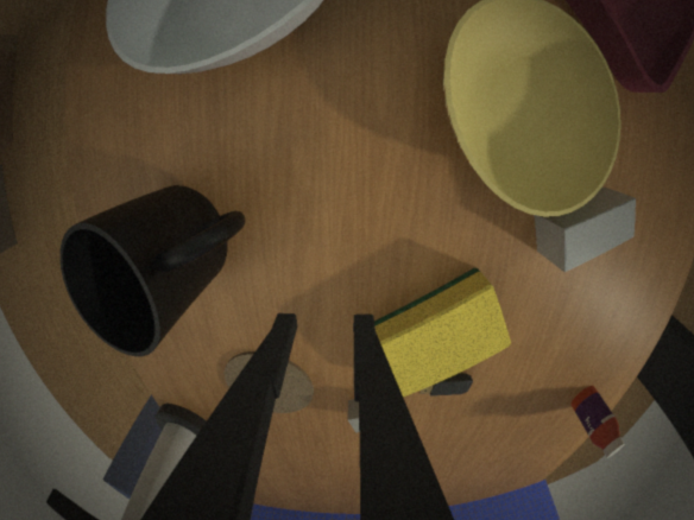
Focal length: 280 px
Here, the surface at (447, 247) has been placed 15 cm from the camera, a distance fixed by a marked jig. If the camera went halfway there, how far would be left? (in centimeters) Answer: 7.5
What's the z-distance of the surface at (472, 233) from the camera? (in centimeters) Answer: 14.6
